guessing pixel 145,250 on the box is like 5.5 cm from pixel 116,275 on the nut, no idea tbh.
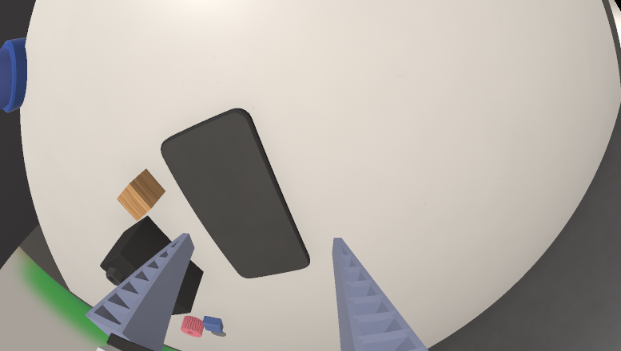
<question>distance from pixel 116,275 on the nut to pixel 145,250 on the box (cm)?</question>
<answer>Straight line: 3.8 cm.</answer>
